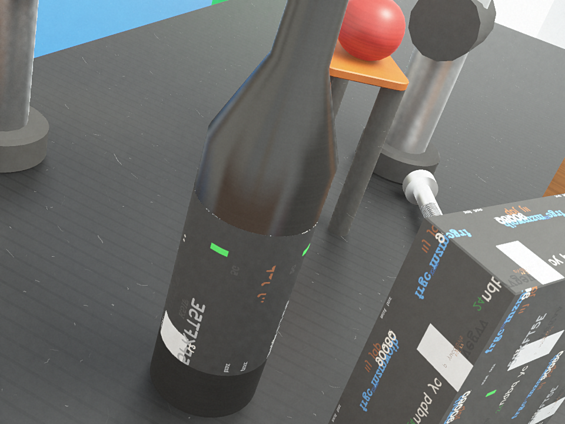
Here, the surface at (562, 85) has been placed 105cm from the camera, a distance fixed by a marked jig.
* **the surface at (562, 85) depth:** 105cm.
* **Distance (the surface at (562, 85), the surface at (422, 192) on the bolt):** 61.8cm.
